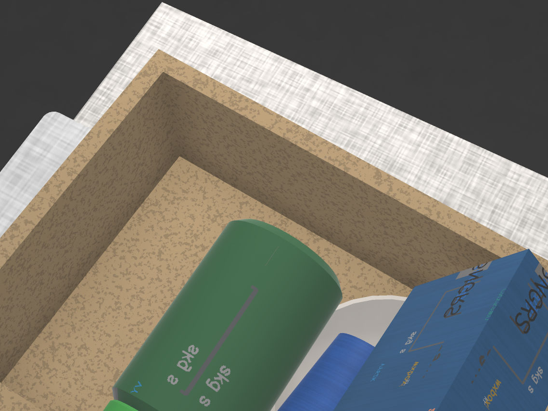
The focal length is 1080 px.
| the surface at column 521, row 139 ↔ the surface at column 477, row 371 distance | 1398 millimeters |
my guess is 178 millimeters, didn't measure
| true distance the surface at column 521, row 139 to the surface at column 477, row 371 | 1398 millimeters |
